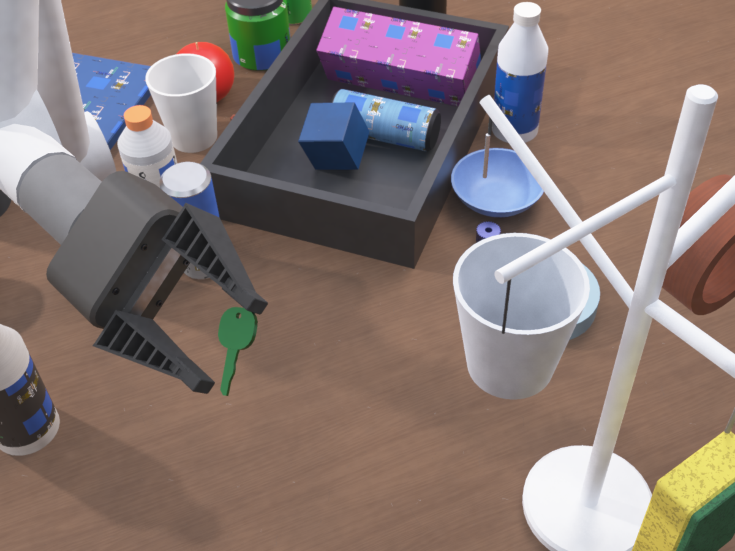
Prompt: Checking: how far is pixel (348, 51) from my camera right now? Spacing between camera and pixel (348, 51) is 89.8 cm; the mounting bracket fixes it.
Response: 89.8 cm

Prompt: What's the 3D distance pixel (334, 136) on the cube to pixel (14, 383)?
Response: 33.4 cm

